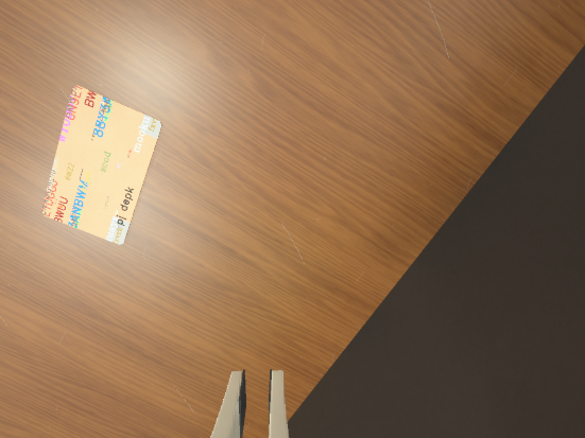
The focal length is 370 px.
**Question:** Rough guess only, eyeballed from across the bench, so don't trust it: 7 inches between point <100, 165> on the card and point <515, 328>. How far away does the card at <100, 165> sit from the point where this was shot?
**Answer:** About 9 inches.

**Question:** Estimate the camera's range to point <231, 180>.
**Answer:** Approximately 9.1 inches.

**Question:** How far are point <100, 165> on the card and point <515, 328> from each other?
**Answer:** About 9.3 inches apart.

